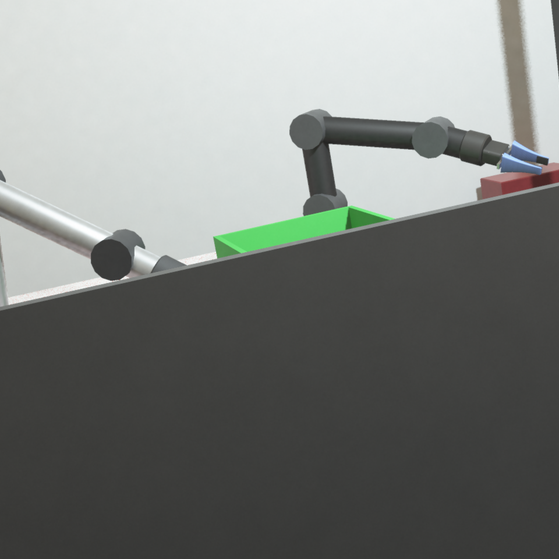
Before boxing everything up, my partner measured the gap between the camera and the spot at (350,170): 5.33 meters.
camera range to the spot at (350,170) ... 5.33 meters
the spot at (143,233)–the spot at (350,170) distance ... 1.13 meters
